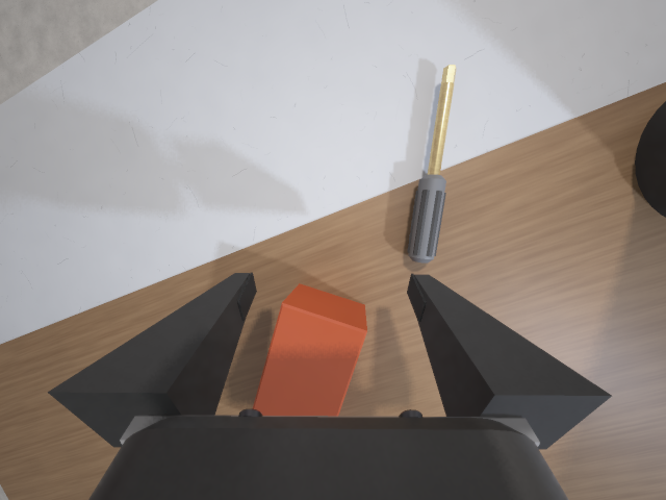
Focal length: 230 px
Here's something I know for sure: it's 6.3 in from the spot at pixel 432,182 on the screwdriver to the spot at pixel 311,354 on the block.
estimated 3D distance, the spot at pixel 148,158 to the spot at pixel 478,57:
12 in
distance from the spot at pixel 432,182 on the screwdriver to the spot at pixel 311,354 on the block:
6.3 in
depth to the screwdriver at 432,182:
7.2 in
